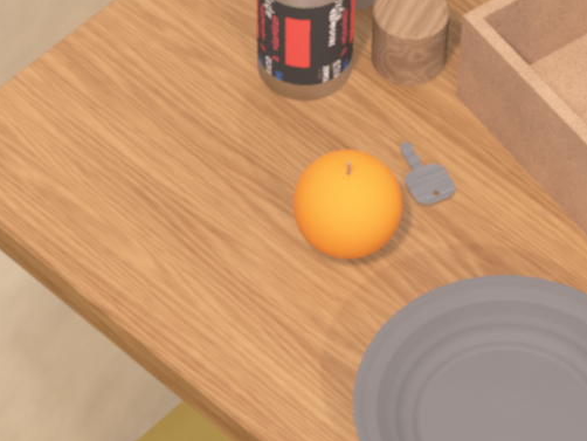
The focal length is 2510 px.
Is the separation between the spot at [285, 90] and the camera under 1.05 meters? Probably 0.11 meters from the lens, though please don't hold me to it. No
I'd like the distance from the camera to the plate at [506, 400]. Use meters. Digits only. 1.4
